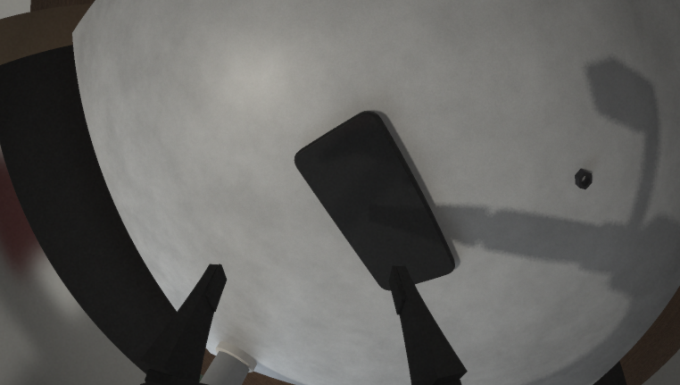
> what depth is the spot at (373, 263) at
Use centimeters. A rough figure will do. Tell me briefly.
The depth of the spot at (373, 263) is 20 cm.
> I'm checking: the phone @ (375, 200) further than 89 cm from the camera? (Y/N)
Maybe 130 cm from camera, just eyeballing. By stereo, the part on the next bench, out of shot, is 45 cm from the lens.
N
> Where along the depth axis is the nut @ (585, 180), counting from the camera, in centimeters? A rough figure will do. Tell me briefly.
The nut @ (585, 180) sits 13 cm from the camera.
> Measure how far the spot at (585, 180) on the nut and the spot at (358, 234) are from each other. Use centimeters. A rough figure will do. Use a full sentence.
The distance from the spot at (585, 180) on the nut to the spot at (358, 234) is 18 cm.
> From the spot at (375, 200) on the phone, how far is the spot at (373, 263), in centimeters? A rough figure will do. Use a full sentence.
As the crow flies, the spot at (375, 200) on the phone to the spot at (373, 263) is 6 cm.
